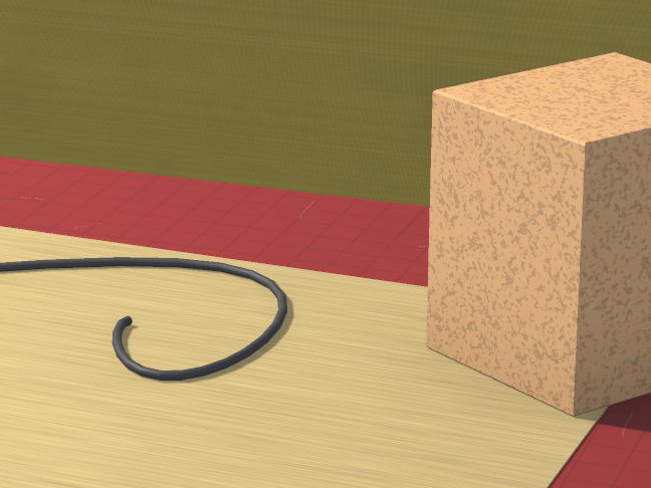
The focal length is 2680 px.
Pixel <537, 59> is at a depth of 135 centimeters.
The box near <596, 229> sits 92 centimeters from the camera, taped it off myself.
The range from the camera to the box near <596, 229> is 92 centimeters.
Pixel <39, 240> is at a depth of 110.7 centimeters.
